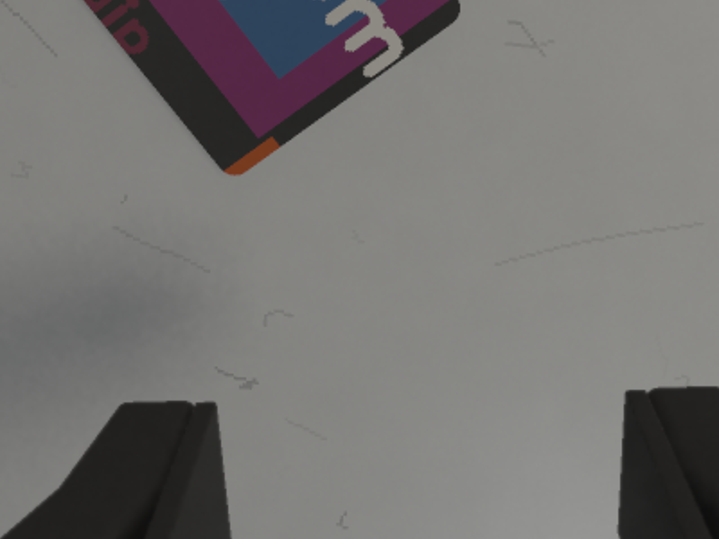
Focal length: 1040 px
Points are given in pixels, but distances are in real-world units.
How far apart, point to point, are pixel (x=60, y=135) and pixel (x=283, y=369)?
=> Roughly 6.3 cm
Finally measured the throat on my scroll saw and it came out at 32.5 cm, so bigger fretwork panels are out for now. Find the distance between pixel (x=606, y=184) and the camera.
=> Roughly 19.9 cm
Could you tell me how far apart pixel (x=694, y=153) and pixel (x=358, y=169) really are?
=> Roughly 6.4 cm
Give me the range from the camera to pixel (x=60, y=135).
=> Roughly 19.5 cm
